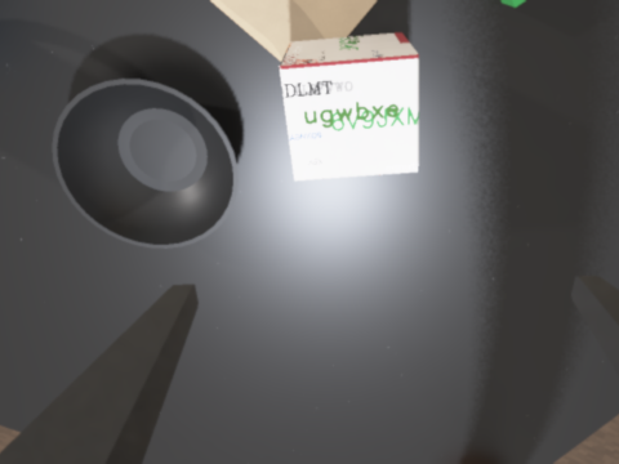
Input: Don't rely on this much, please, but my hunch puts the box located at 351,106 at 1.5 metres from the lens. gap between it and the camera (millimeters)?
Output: 266
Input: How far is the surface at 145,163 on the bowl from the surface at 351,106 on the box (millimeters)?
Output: 173
